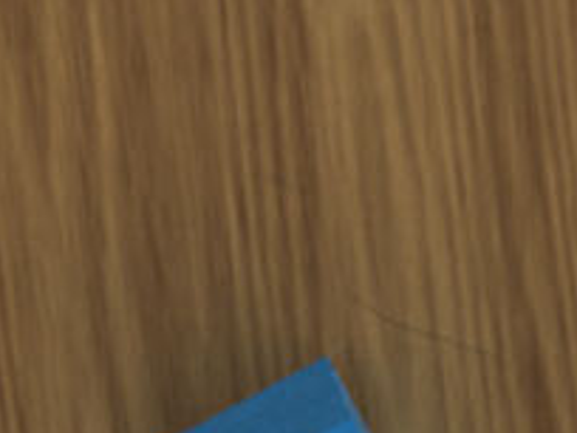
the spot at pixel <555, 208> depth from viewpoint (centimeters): 20.7
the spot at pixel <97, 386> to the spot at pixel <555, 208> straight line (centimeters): 6.5
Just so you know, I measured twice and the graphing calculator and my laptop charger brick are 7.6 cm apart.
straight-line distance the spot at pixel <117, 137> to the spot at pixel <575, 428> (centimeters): 7.2
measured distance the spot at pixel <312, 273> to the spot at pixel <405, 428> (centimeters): 2.4
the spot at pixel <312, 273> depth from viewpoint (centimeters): 20.6
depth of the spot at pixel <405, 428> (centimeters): 21
